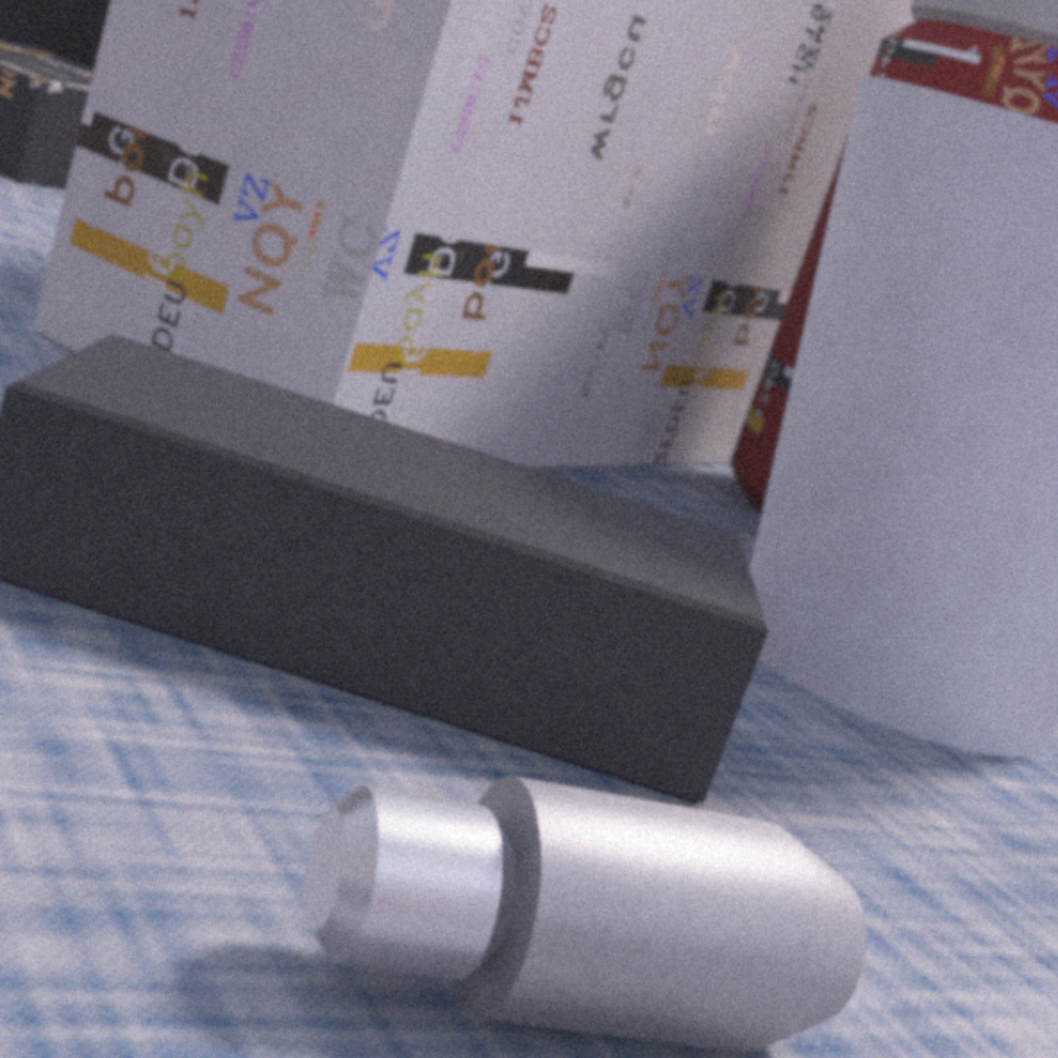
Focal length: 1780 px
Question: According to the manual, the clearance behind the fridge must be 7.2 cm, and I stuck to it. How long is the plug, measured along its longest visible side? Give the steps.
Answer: Depth ~ 14.0 cm
Edge pixels: (308, 866), (862, 958)
Size in the image = sqrt((862 - 308)**2 + (958 - 866)**2) = 562 px
Real size = depth * size in the image / focal length = 14.0 * 562 / 1780 = 4.4 cm
